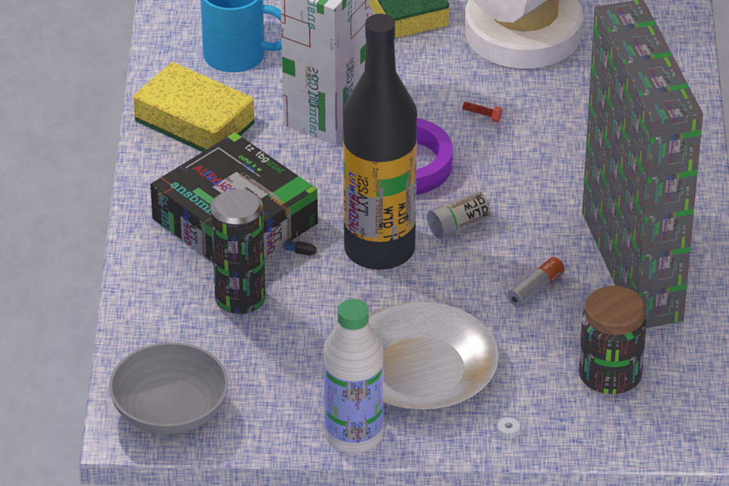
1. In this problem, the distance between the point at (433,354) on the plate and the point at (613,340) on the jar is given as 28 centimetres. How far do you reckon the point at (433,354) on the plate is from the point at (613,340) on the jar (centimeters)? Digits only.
28
